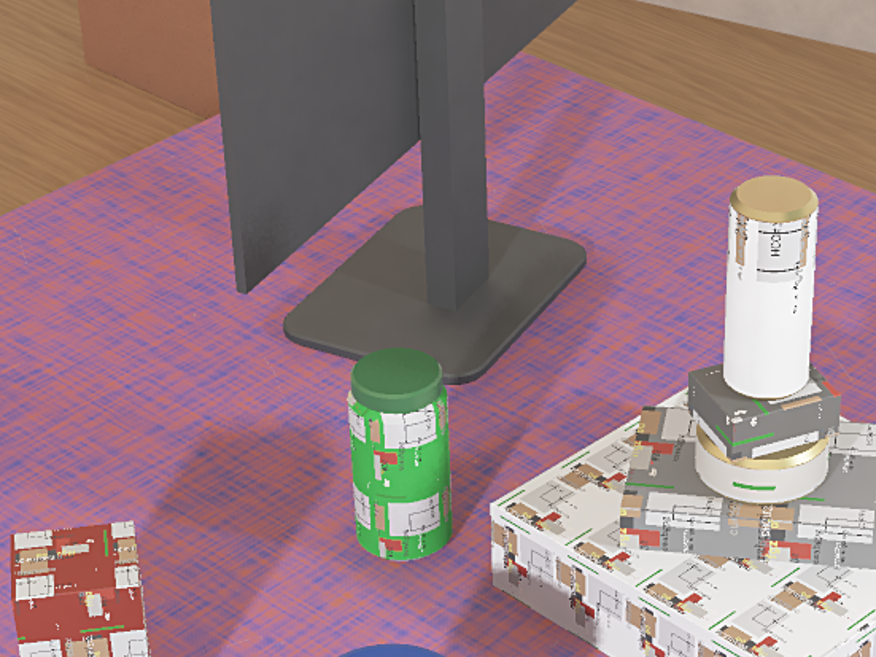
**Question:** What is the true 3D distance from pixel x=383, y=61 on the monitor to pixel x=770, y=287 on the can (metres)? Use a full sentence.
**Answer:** In the real scene, pixel x=383, y=61 on the monitor and pixel x=770, y=287 on the can are separated by 0.42 m, point to point.

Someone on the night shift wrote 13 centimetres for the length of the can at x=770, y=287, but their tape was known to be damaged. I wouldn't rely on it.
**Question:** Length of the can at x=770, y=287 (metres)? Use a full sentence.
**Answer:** The longest visible dimension of the can at x=770, y=287 is 0.14 m.

